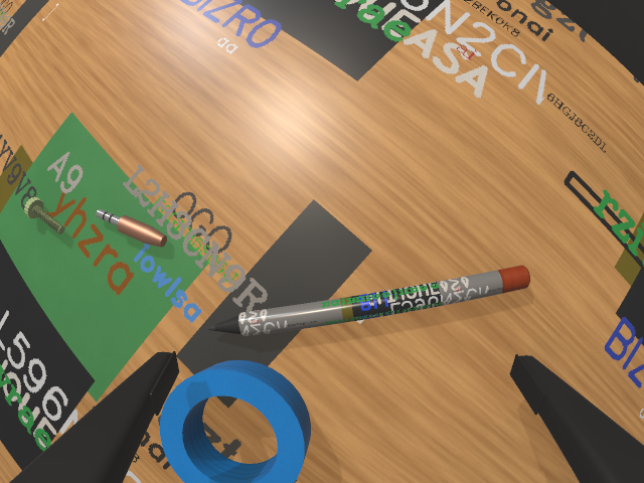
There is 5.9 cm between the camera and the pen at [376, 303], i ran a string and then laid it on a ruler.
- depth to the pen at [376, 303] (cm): 5.9
